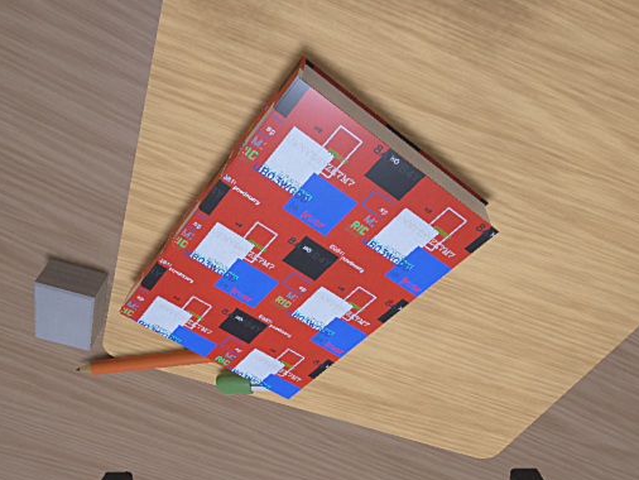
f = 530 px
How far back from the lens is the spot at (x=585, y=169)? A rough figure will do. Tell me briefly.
The spot at (x=585, y=169) sits about 11 inches away.
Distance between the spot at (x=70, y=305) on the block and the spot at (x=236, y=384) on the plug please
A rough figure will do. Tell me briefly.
It comes to 5 inches.
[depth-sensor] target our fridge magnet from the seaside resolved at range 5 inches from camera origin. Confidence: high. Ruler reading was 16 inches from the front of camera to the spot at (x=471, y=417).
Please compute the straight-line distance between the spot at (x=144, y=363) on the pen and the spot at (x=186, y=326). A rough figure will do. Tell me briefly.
Straight line: 3 inches.
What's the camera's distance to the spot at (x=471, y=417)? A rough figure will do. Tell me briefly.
No need to estimate: it's 16 inches.
